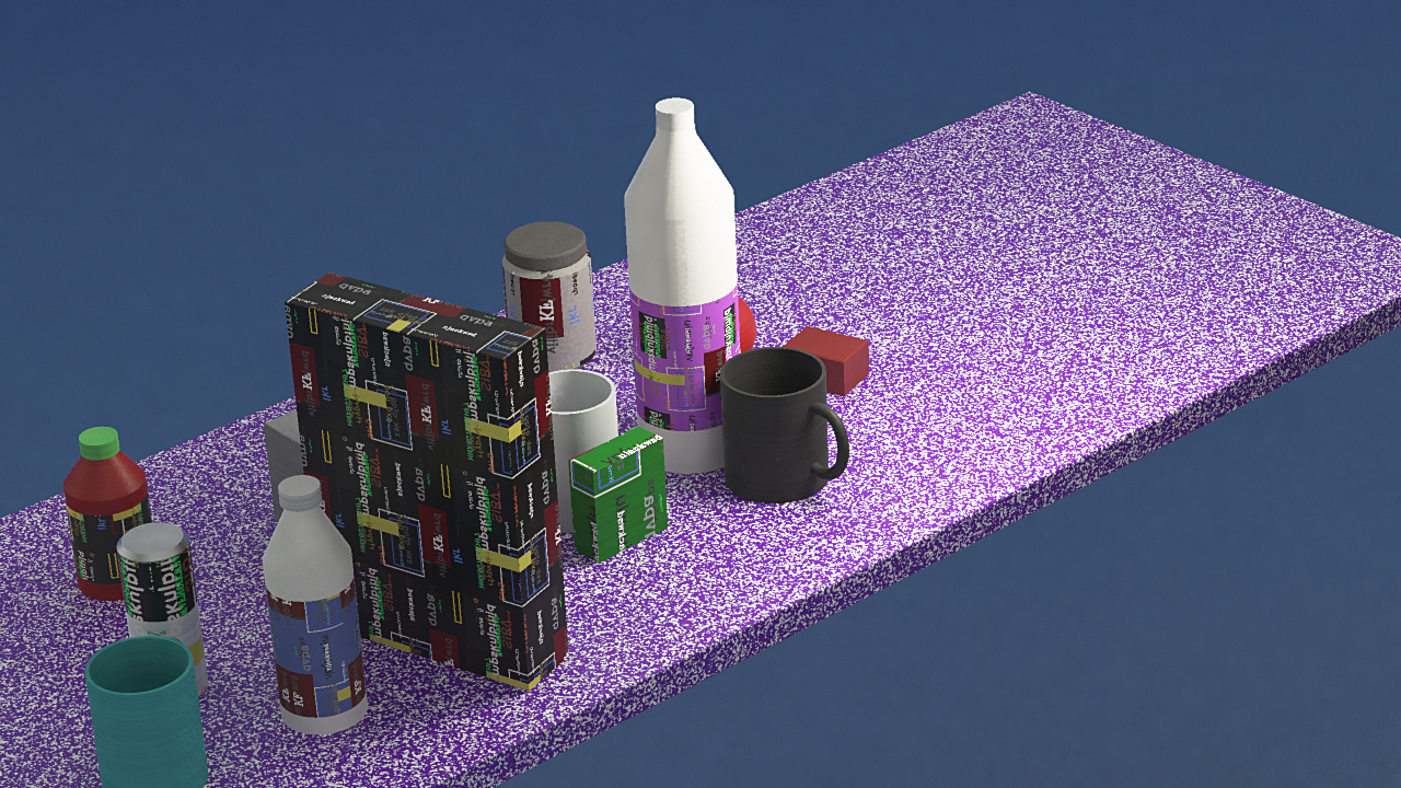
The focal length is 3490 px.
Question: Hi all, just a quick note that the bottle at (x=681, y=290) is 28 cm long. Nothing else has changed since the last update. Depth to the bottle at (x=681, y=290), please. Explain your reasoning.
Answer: Actual size ≈ 28.0 cm (given)
Edges: (673, 98), (694, 473)
Size in the image = √((694 − 673)² + (473 − 98)²) = 376 px
Distance = focal length × actual size ÷ size in the image = 3490 × 28.0 ÷ 376 = 259.9 cm
